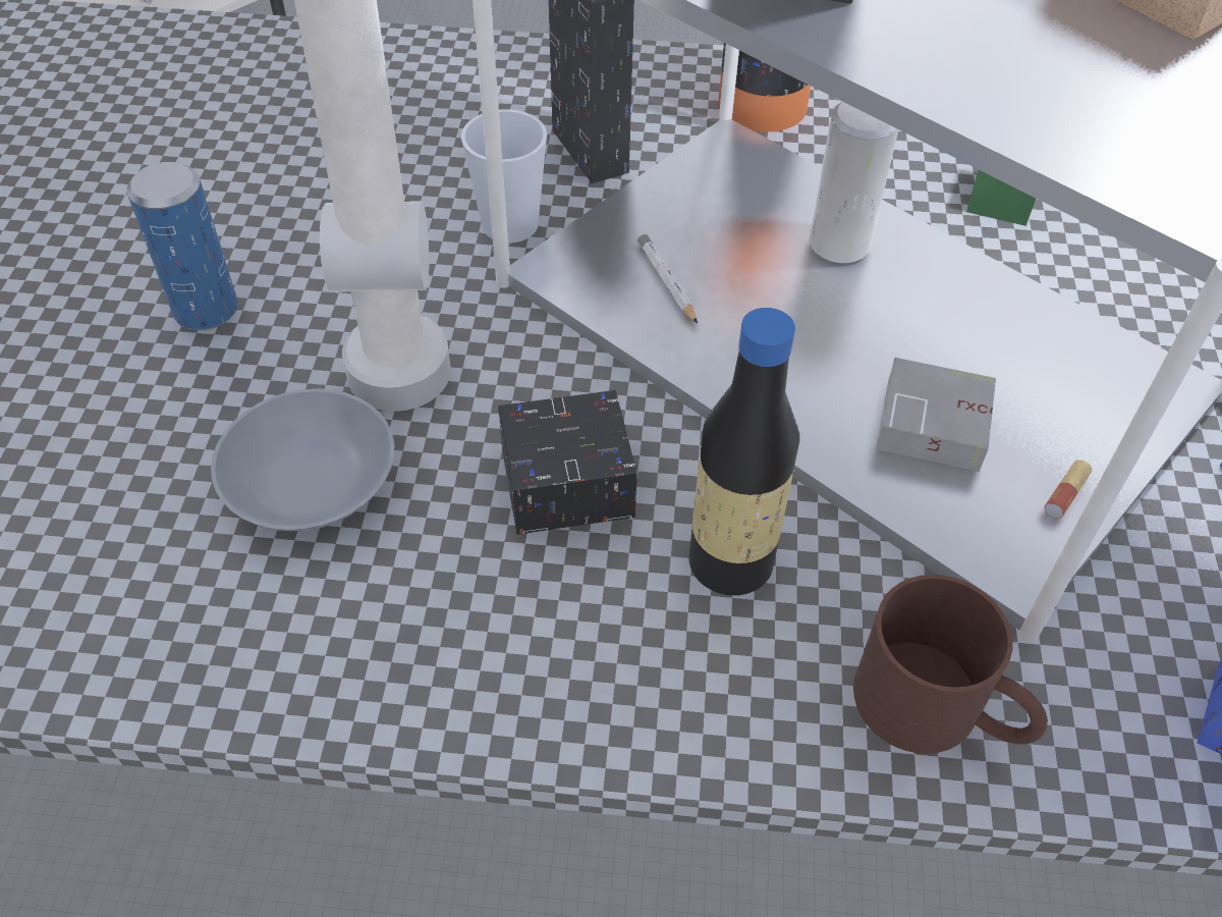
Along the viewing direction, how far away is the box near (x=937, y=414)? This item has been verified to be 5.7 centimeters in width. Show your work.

Physical span ≈ 5.7 cm (your figure)
Endpoints: (884, 403), (990, 425)
Apparent span = √((990 − 884)² + (425 − 403)²) = 108 px
Focal length ≈ 1210 px
Distance from the camera = focal length × physical span / apparent span = 1210 × 5.7 / 108 = 63.9 cm
